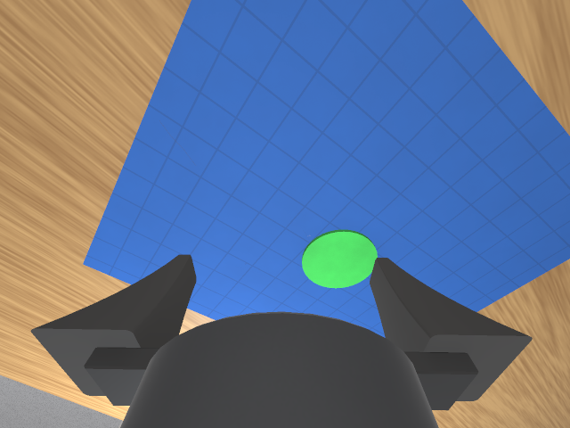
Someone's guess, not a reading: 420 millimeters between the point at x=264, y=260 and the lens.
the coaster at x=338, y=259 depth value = 299 millimeters
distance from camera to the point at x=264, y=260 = 306 millimeters
